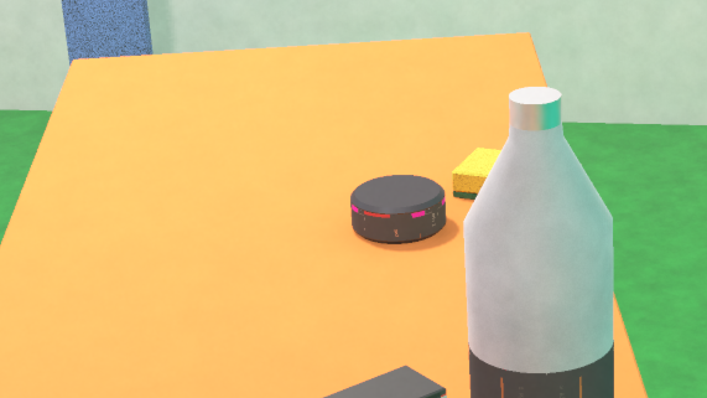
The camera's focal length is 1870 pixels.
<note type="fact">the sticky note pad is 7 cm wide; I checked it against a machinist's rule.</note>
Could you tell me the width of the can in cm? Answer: 8.3
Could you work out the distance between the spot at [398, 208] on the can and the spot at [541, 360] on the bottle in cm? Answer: 56.5
